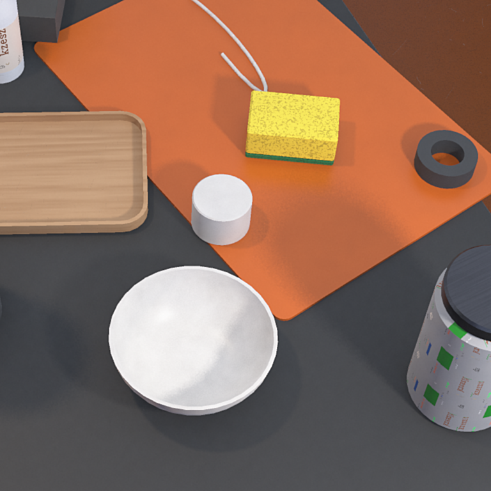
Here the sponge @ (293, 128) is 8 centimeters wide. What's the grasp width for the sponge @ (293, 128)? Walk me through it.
Actual span: about 8.0 cm (from the question)
No estimate is needed, so the answer is 8.0 cm.
